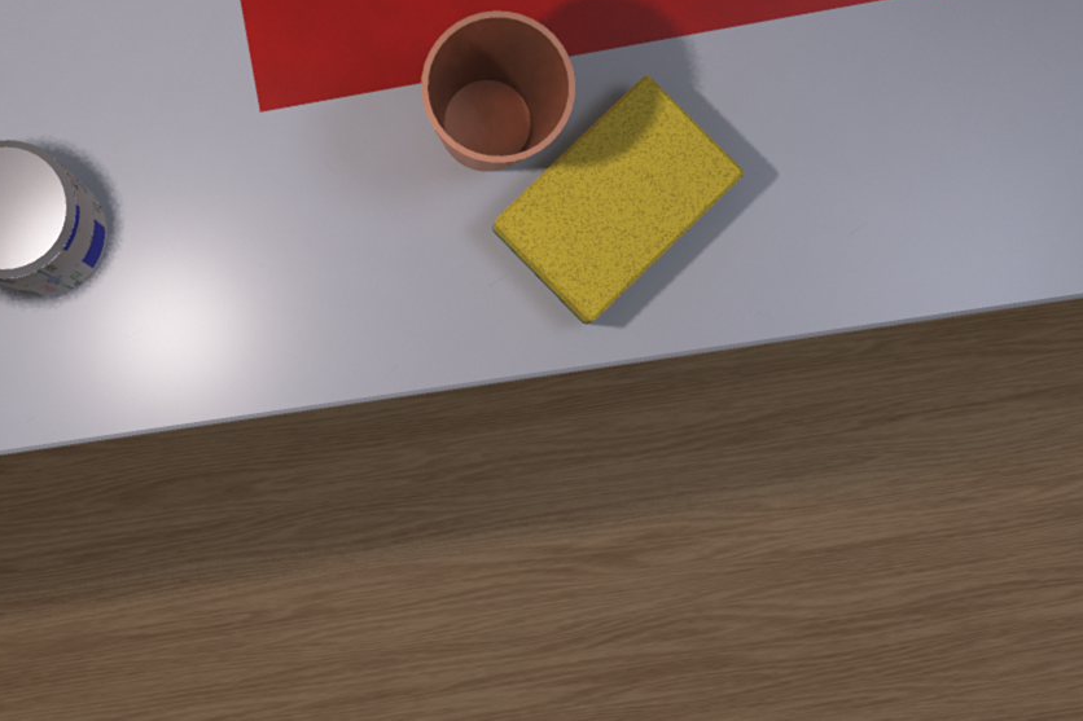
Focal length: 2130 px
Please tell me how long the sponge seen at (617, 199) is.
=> 0.114 m.
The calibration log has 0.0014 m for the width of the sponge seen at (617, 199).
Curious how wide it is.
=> That 0.0014 m doesn't fit this picture. I'd estimate 0.072 m.
